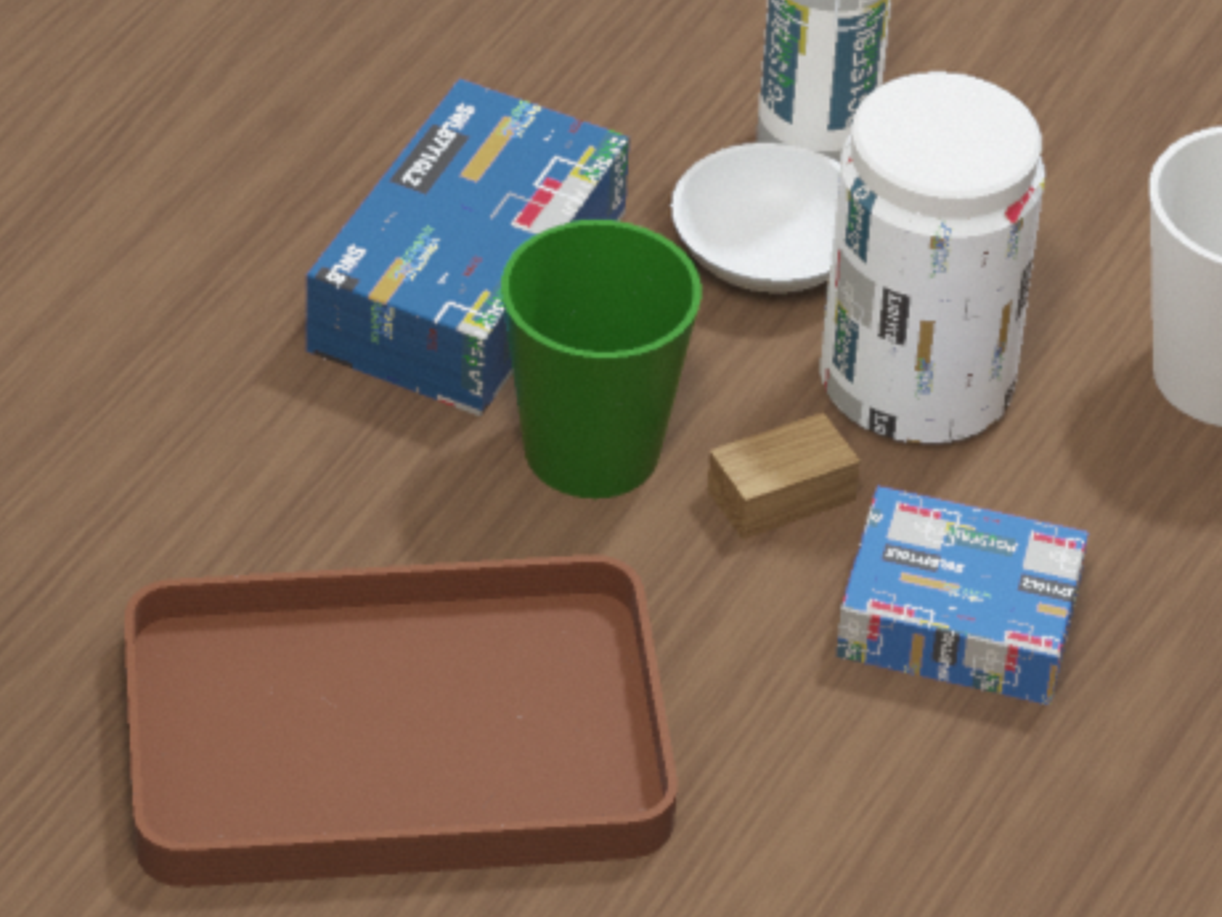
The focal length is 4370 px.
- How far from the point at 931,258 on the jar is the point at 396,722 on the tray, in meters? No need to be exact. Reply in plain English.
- My estimate is 0.3 m.
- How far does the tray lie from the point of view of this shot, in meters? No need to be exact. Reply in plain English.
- Estimated at 1.7 m.
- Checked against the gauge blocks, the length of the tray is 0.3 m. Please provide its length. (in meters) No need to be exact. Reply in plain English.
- It's 0.3 m long.
